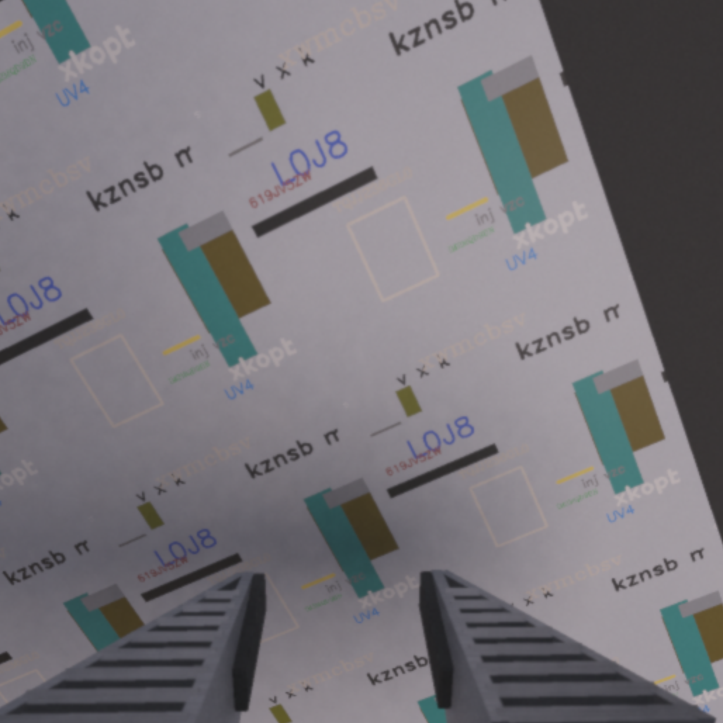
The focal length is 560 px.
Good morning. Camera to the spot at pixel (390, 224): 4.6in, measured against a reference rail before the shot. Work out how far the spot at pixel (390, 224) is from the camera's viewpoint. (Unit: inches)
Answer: 4.6in.
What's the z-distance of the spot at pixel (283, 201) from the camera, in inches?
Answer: 4.5in.
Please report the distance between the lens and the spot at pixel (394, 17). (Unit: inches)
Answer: 4.2in.
